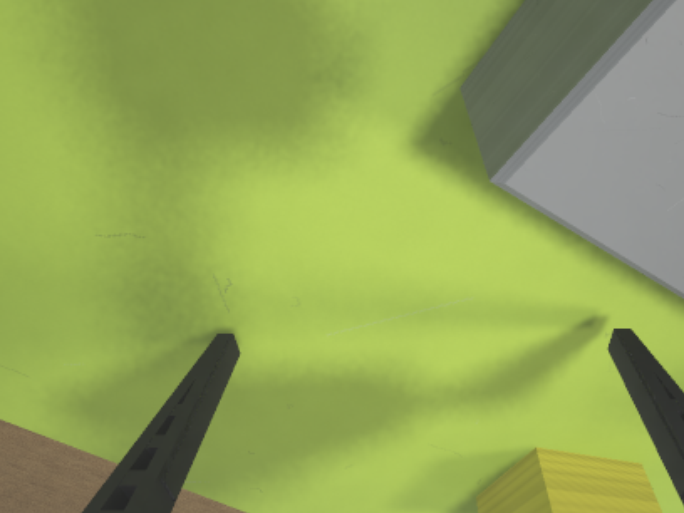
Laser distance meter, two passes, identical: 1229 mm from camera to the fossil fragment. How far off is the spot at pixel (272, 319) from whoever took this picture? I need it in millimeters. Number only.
128

